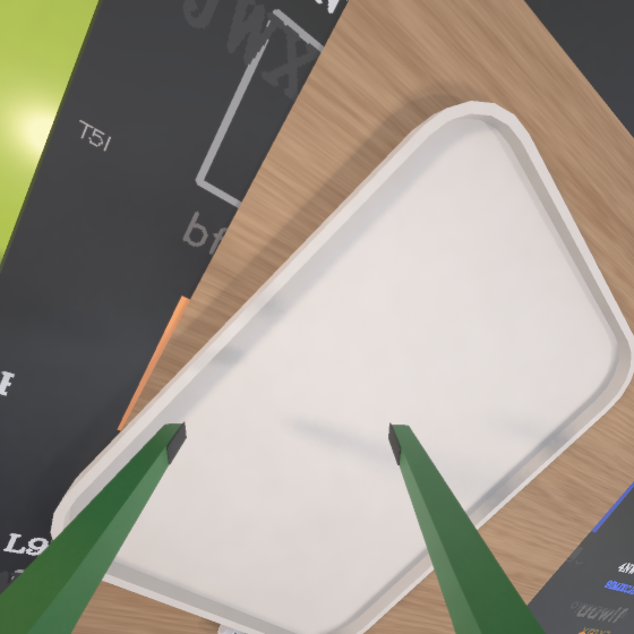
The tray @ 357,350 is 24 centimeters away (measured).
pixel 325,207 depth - 20.8 centimeters
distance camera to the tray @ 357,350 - 24 centimeters
